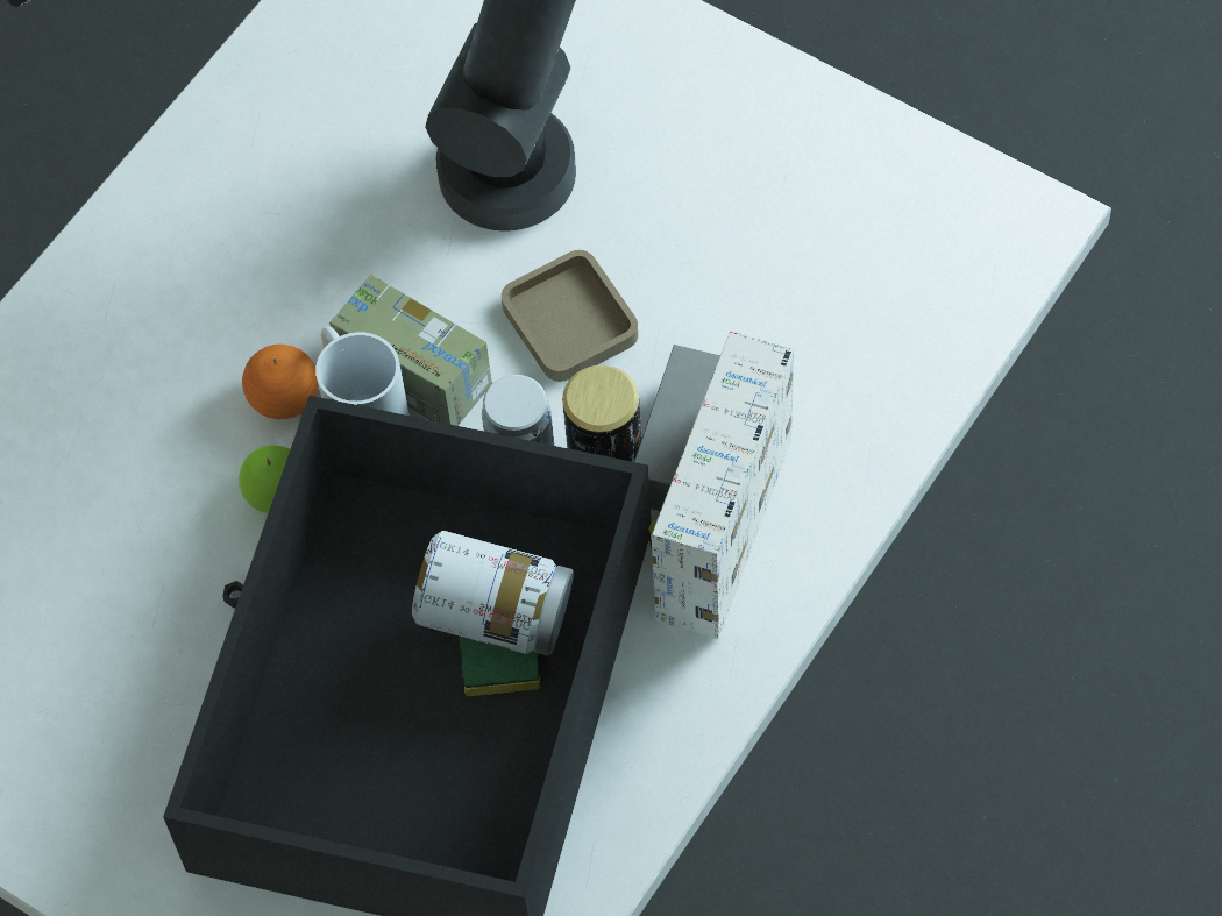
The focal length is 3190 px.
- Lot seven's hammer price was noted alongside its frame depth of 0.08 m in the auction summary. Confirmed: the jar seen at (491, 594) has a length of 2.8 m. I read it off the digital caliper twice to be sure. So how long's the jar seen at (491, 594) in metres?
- I think there's been a mix-up: it looks like 0.13 m, not 2.8 m.
